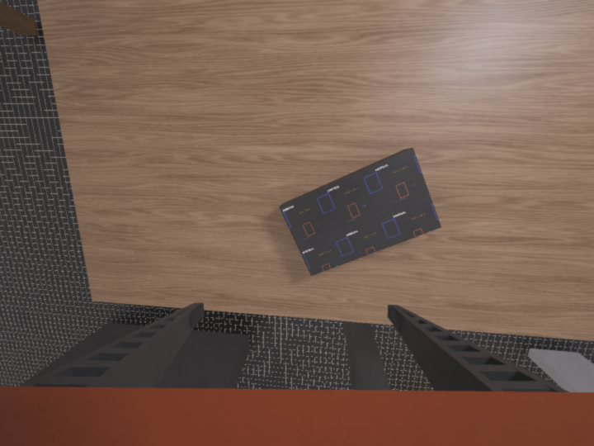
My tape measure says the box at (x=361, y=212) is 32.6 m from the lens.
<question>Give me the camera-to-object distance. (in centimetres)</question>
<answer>32.6 m can't be right. It looks like about 32.6 cm.</answer>
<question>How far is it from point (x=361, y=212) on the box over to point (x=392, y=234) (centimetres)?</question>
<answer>Roughly 4.9 cm</answer>
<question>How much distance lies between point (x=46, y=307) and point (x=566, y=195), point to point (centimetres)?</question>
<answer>Roughly 236.4 cm</answer>
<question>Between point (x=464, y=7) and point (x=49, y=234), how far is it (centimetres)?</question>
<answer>Roughly 202.4 cm</answer>
